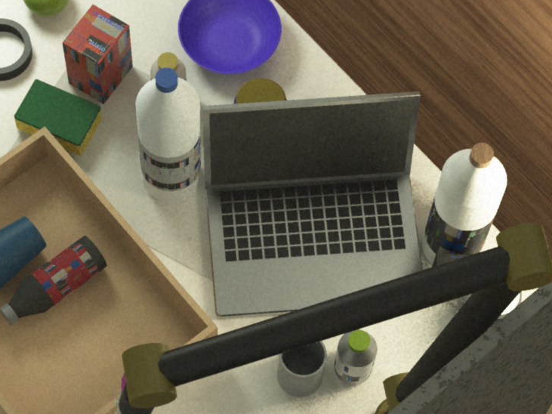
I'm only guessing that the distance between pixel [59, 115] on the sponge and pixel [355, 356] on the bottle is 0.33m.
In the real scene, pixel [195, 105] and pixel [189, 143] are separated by 0.07m, point to point.
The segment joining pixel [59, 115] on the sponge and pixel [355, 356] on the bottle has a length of 0.58m.
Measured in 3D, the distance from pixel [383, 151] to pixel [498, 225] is 0.6m.
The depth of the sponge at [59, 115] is 2.57m.
